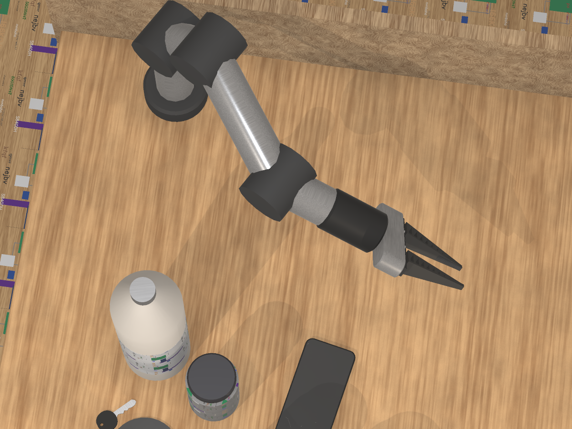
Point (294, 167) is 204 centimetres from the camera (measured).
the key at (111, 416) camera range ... 216 centimetres.
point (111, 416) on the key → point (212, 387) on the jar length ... 17 centimetres.
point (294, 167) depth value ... 204 centimetres.
